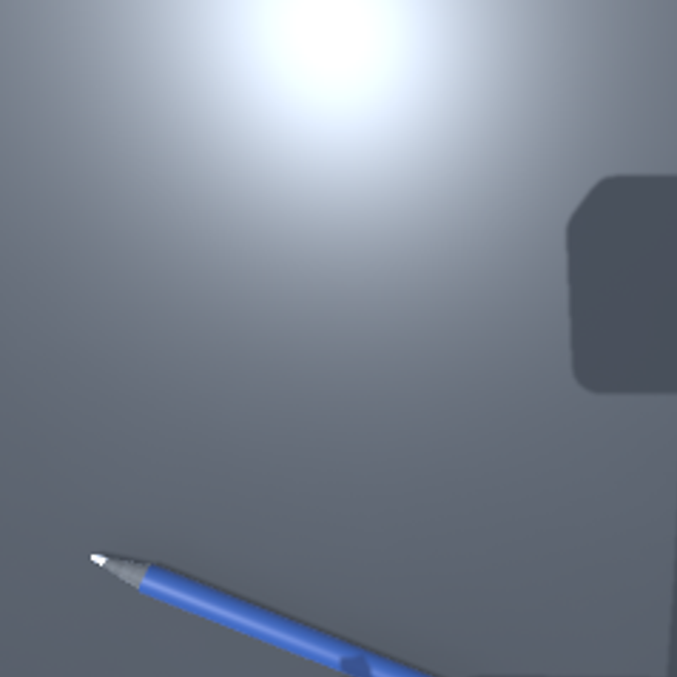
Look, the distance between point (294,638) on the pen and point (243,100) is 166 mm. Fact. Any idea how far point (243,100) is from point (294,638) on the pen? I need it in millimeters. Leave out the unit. 166
